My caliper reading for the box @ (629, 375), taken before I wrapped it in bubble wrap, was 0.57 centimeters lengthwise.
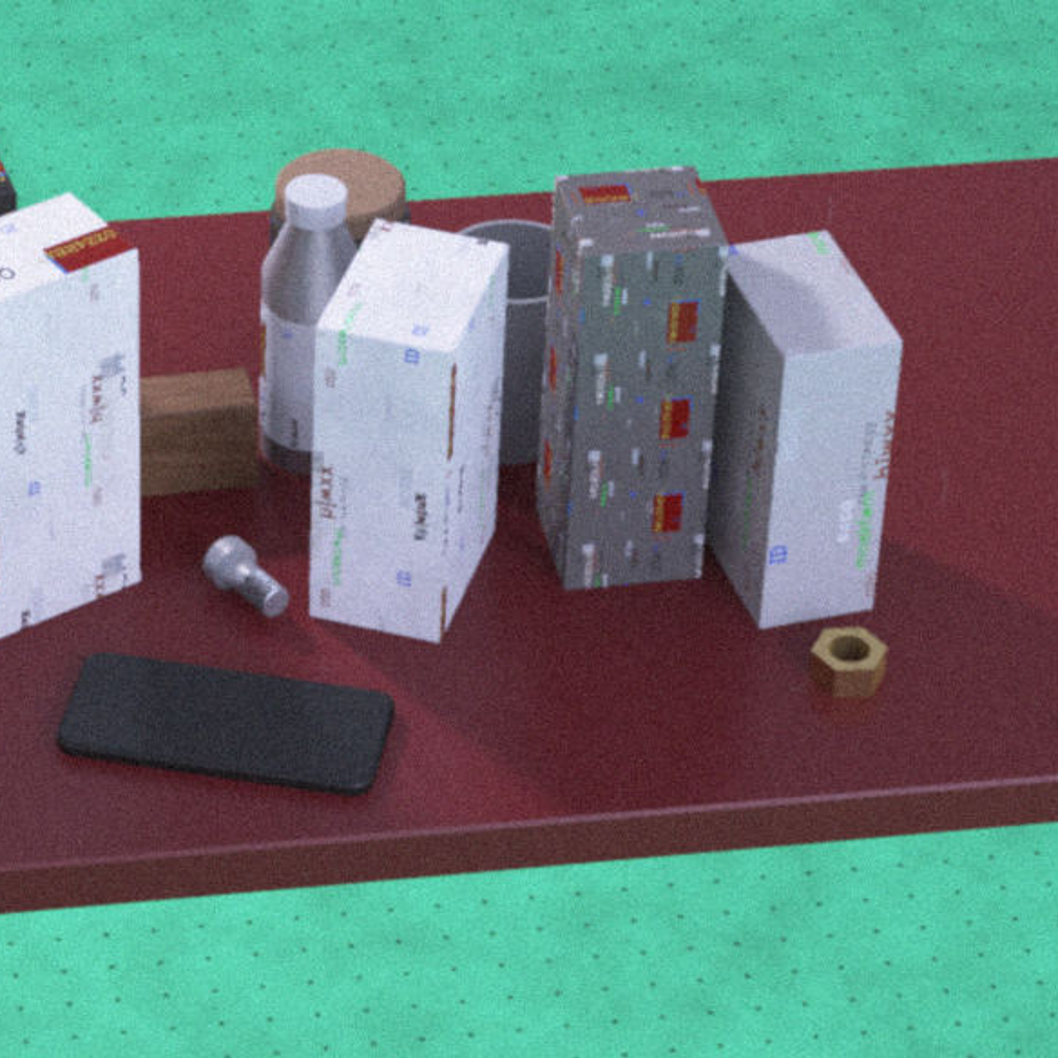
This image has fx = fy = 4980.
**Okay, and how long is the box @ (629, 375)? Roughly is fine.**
That 0.57 centimeters doesn't fit this picture. I'd estimate 21 centimeters.

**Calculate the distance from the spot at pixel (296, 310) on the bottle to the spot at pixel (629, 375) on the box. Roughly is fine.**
Approx. 18 centimeters.

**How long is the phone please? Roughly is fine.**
Approx. 15 centimeters.

